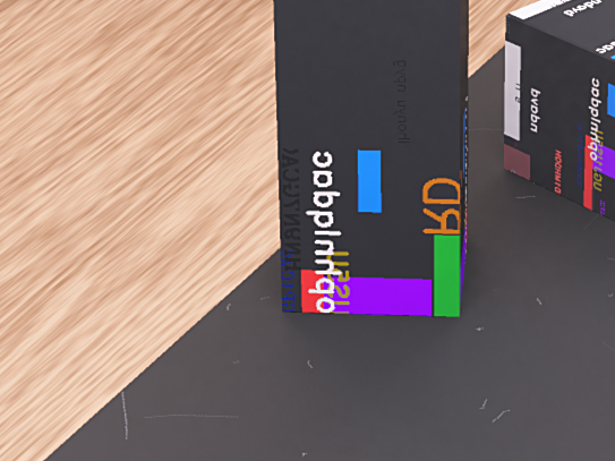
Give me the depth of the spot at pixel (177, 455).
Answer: ~111.2 centimetres.
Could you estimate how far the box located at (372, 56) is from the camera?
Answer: ~114.4 centimetres.
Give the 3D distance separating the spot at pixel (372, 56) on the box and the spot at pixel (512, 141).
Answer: ~16.2 centimetres.
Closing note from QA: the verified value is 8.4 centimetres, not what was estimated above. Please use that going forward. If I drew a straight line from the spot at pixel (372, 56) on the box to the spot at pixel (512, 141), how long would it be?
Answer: 8.4 centimetres.
